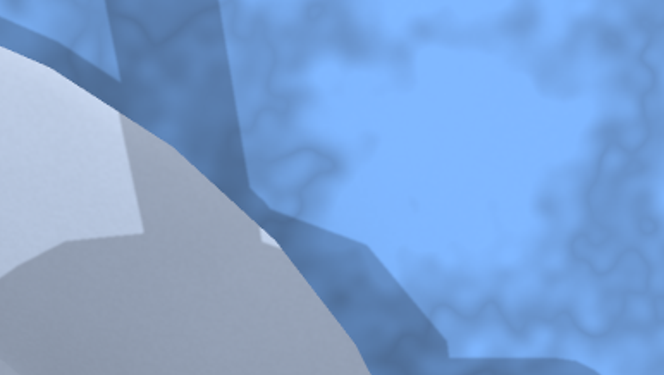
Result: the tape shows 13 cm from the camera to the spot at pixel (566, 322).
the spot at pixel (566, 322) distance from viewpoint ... 13 cm
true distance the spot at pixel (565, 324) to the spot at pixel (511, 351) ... 0.7 cm
